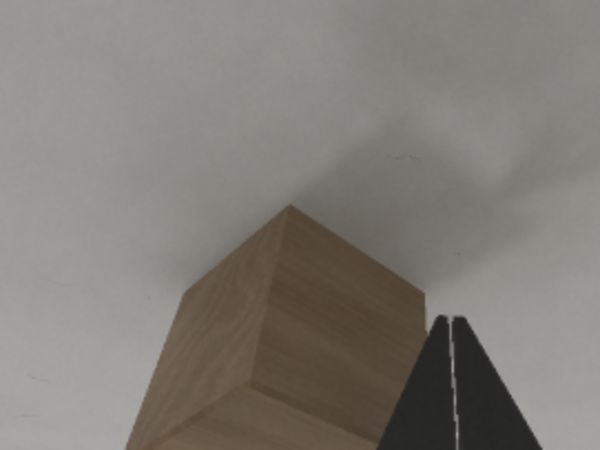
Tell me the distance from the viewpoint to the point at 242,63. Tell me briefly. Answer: 10.3 cm, roughly.
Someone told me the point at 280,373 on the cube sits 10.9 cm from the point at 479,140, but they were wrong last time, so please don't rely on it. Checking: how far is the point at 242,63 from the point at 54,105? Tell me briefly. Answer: Straight line: 4 cm.
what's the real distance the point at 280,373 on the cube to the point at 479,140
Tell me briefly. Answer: ~5.9 cm
